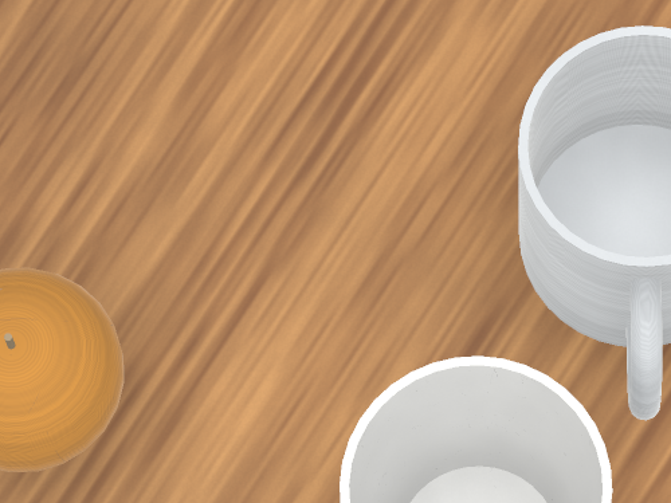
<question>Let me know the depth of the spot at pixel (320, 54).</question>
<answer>161 cm</answer>
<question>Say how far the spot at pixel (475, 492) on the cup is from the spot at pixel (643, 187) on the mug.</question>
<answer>12 cm</answer>
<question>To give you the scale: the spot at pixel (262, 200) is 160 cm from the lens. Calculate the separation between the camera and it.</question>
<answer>160 cm</answer>
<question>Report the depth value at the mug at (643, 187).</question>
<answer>159 cm</answer>
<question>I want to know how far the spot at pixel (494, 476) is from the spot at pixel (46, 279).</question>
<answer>16 cm</answer>
